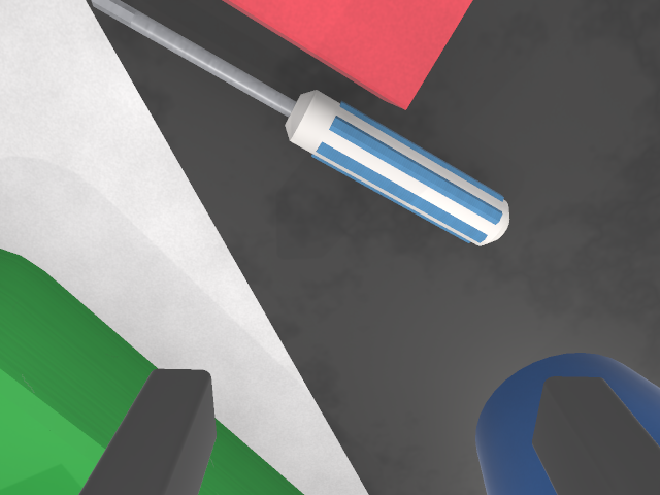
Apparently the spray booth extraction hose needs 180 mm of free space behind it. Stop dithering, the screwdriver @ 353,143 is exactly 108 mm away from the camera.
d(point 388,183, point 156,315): 74 mm
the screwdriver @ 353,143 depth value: 108 mm
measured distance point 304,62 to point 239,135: 23 mm
